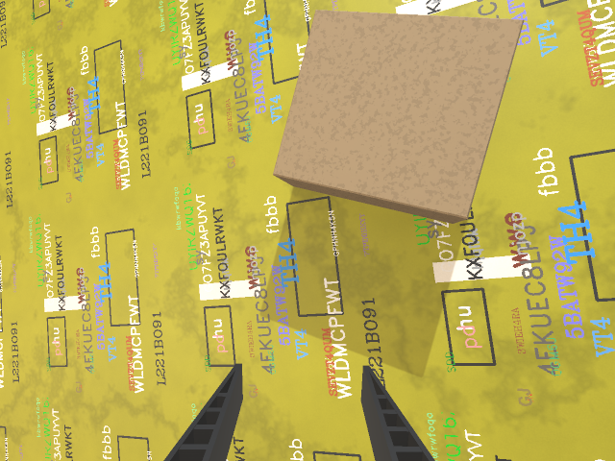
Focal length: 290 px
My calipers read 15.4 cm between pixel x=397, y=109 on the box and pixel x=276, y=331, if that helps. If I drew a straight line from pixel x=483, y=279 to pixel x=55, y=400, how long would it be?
It comes to 34.8 cm.
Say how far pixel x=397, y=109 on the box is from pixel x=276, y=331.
I get 15.4 cm.
